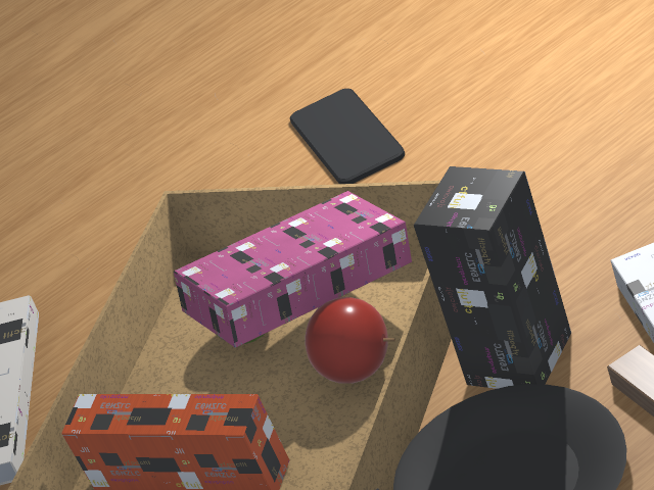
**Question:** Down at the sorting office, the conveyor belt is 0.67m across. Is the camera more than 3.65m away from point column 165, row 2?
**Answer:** No.

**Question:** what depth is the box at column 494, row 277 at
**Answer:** Roughly 1.73m.

